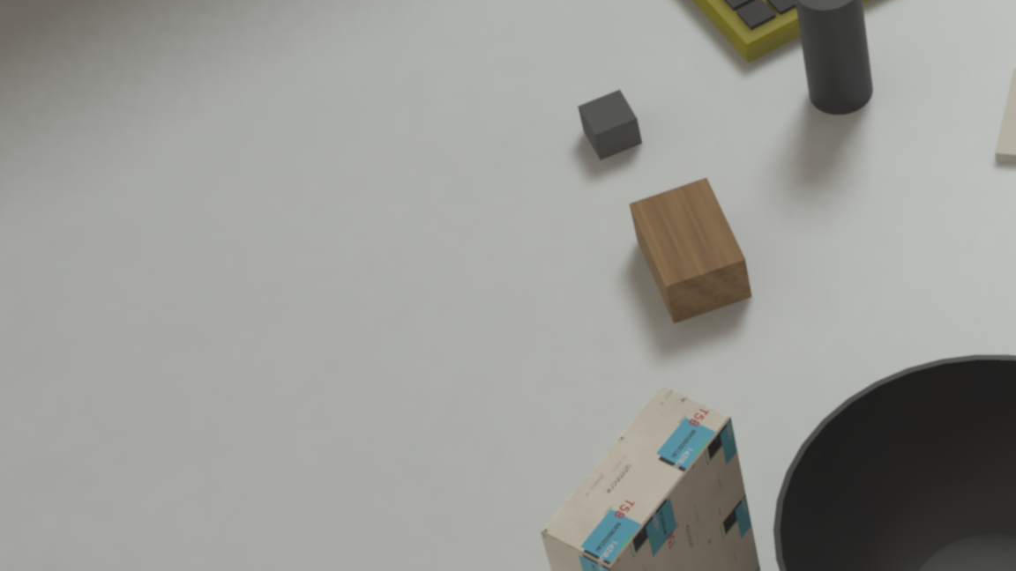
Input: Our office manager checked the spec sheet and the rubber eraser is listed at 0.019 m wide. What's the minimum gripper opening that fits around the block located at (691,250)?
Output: 0.05 m
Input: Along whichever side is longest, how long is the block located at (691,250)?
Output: 0.07 m
